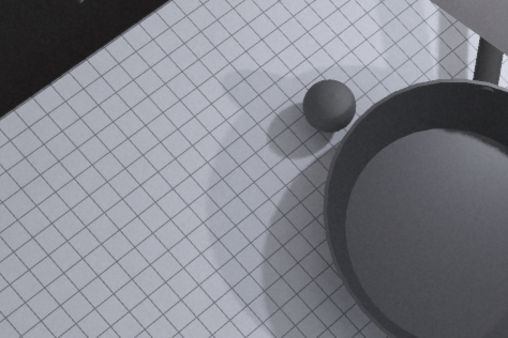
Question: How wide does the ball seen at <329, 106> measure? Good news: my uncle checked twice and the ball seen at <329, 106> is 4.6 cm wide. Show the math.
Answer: Physical size = 4.6 cm (given)
There's nothing to calculate: the width is 4.6 cm.
